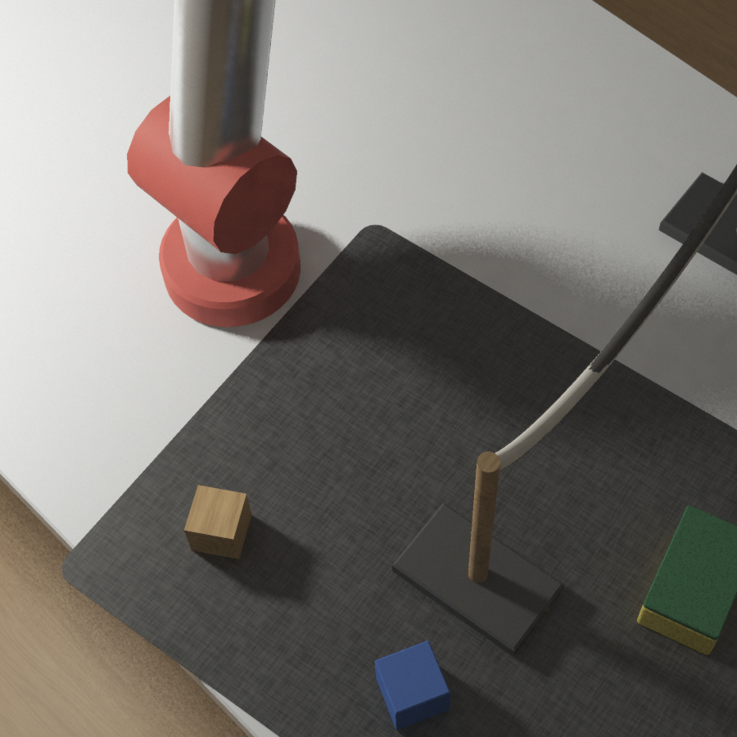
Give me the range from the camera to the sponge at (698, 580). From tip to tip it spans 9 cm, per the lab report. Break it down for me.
Actual size ~ 9.0 cm, as given
Opposite edges: (672, 639), (725, 520)
Size in the image = sqrt((725 - 672)**2 + (639 - 520)**2) = 130 px
Focal length ~ 1370 px
Depth = focal length * actual size / size in the image = 1370 * 9.0 / 130 = 94.8 cm
